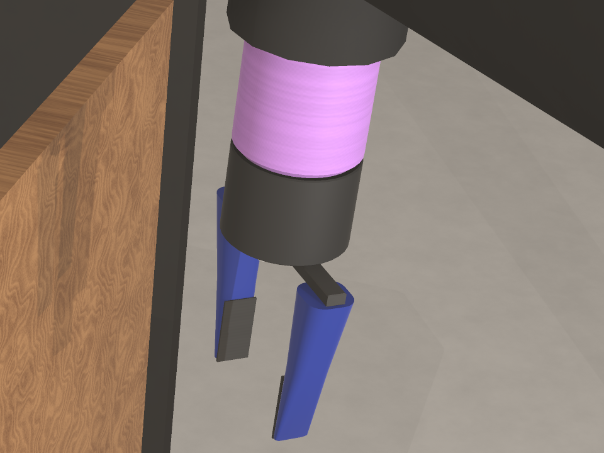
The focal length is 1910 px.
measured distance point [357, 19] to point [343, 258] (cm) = 221.8
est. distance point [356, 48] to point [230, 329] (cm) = 19.9
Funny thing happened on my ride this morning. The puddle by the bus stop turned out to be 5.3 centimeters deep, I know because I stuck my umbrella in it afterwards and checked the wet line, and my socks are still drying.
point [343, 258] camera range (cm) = 300.1
